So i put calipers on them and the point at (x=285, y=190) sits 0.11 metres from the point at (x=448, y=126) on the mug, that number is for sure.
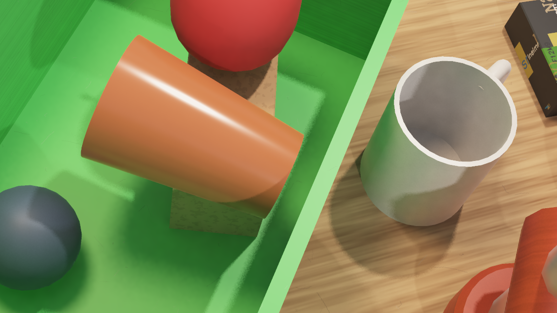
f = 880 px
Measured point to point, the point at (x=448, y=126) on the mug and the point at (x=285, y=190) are 0.11 metres apart.
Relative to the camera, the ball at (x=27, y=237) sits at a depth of 0.435 metres.
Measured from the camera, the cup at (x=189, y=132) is 0.408 metres away.
